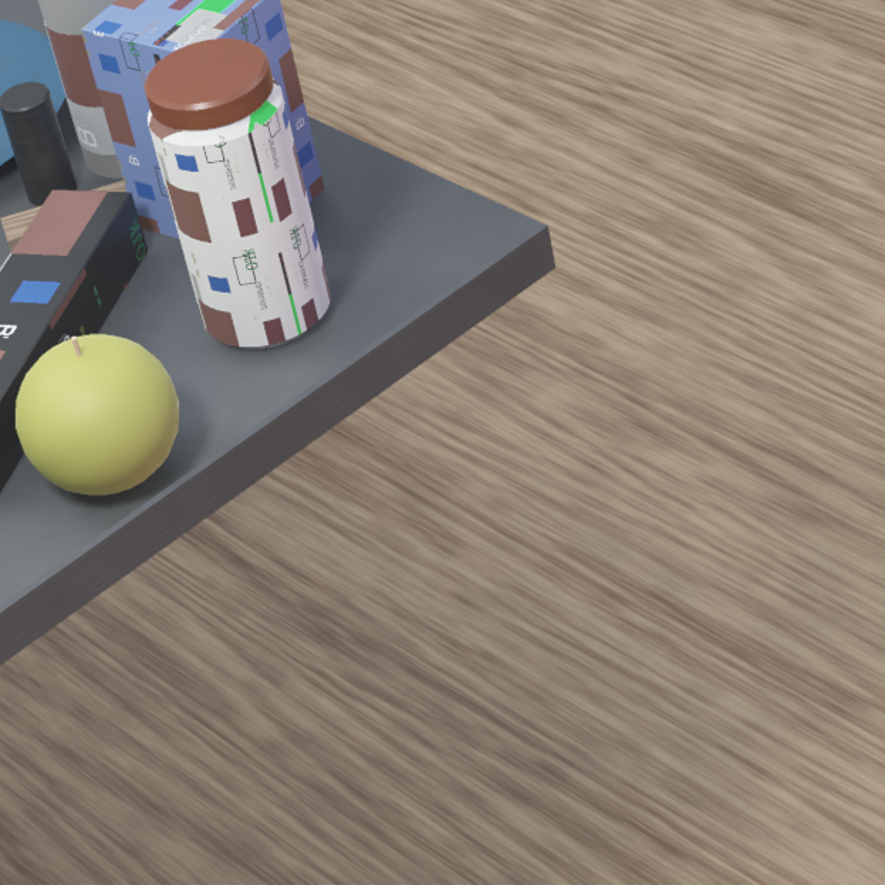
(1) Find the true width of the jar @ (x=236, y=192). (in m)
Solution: 0.06 meters
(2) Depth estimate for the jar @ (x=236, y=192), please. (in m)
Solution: 1.42 meters
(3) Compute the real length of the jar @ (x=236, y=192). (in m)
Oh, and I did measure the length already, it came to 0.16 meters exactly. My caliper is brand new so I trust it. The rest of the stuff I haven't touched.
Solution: 0.16 meters
